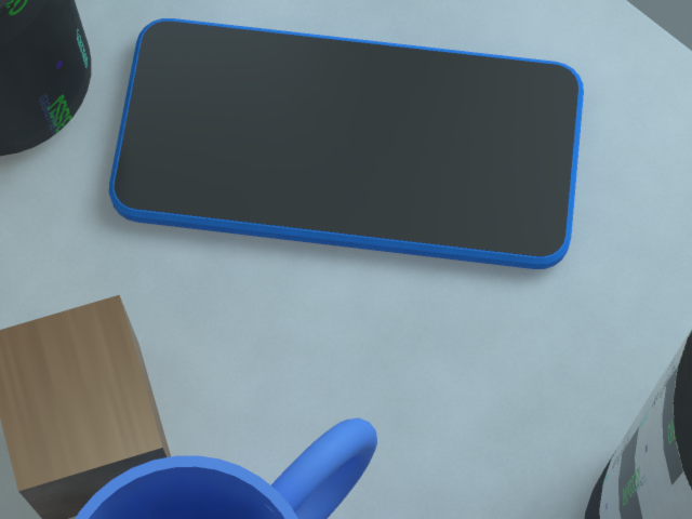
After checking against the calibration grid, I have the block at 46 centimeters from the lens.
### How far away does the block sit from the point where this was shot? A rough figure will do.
46 centimeters

